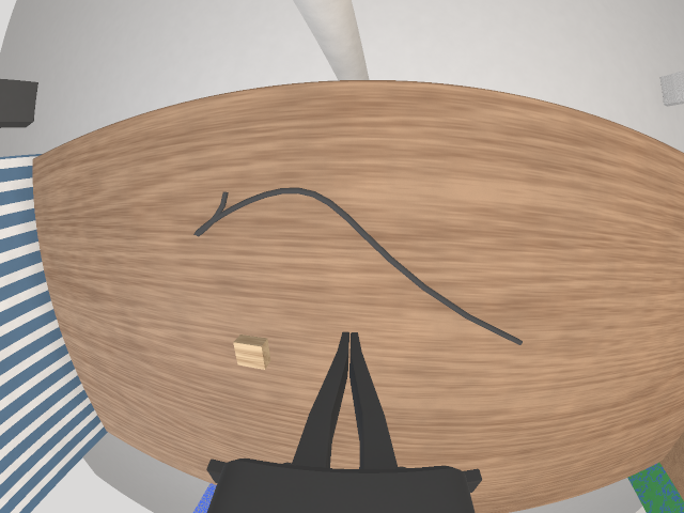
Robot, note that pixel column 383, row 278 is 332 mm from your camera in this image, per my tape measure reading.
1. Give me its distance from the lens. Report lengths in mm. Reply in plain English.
Depth: 332 mm.
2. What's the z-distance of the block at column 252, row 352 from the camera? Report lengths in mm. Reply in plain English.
The depth is 362 mm.
